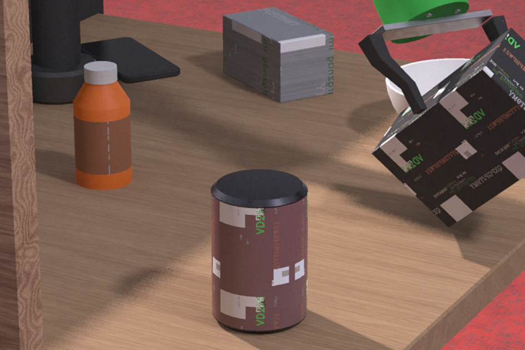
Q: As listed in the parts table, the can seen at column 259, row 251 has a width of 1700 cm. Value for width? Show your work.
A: 1700 cm can't be right, so I'll go by the picture.
Depth ≈ 144.8 cm
Opposite edges: (211, 251), (307, 251)
Apparent size = 307 - 211 = 96 px
Focal length ≈ 1900 px
Physical size = depth * apparent size / focal length = 144.8 * 96 / 1900 = 7.3 cm
